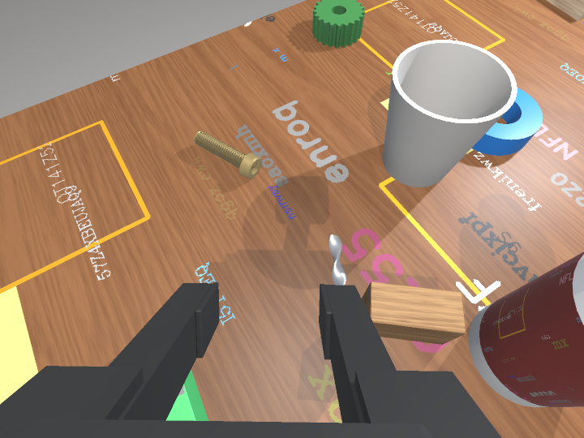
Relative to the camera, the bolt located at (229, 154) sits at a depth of 27 centimetres.
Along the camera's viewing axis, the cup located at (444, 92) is 25.4 centimetres out.
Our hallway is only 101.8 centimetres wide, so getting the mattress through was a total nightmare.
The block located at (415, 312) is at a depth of 19 centimetres.
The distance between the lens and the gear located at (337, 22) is 33.3 centimetres.
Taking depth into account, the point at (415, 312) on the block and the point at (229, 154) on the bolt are 17.1 centimetres apart.
